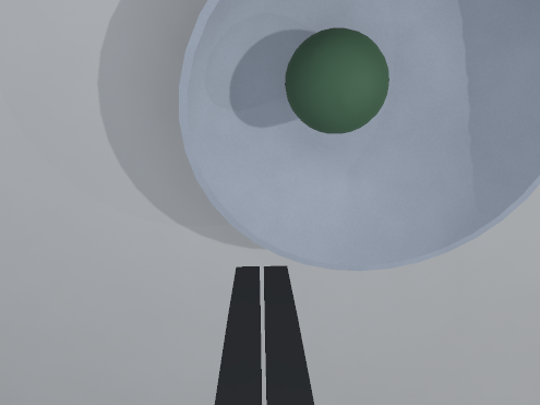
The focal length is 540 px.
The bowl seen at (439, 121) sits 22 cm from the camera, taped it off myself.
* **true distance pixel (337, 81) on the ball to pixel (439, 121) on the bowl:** 7 cm
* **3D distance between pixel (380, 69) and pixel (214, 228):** 11 cm
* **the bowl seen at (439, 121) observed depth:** 22 cm
